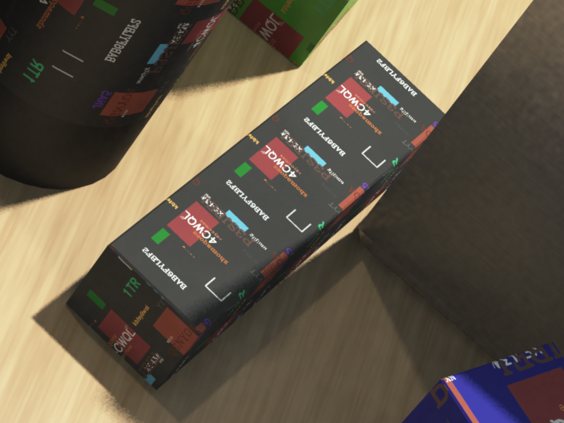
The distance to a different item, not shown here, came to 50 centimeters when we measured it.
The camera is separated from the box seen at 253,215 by 116.8 centimeters.
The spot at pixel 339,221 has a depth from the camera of 121.5 centimeters.
